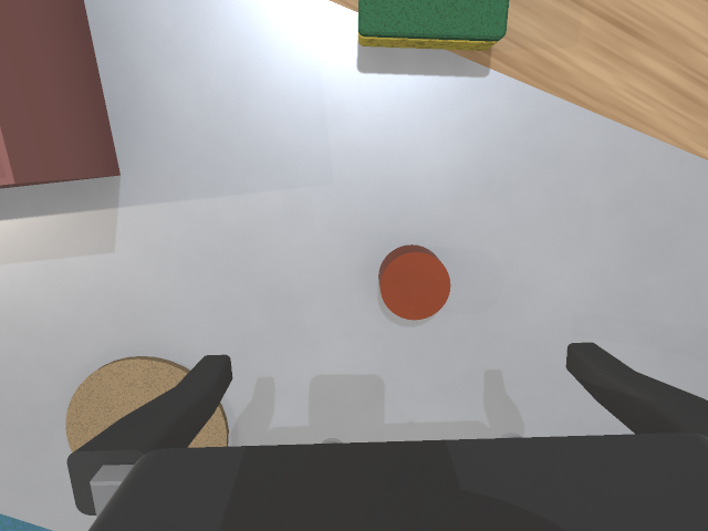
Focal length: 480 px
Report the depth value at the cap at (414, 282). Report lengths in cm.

22 centimetres

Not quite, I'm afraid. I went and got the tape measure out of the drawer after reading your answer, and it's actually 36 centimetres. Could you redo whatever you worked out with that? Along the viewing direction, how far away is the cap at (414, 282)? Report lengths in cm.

36 centimetres

